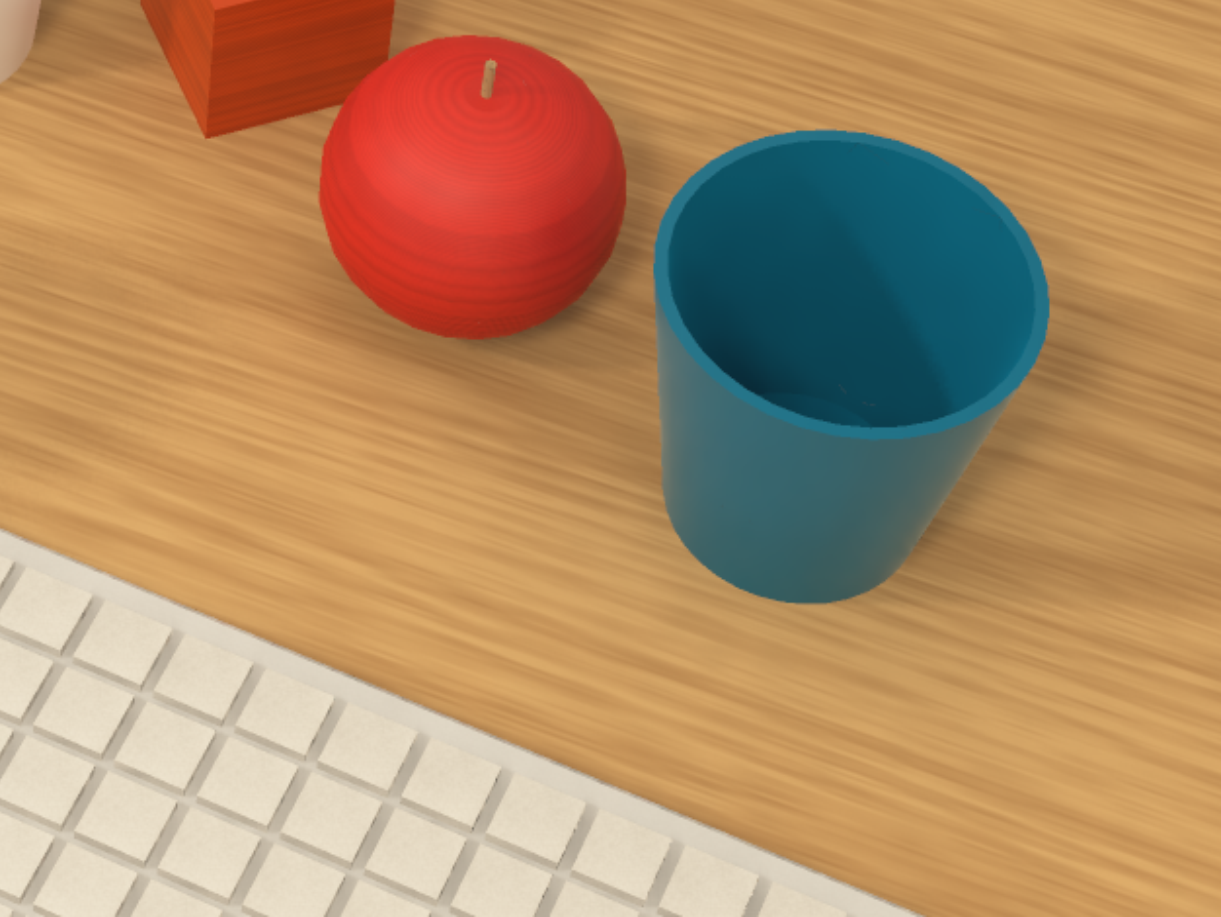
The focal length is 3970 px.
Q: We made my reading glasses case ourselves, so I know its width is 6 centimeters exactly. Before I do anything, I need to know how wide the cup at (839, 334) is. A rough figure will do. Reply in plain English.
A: About 8 centimeters across.
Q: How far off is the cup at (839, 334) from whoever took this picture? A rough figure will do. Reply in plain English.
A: That's 90 centimeters.
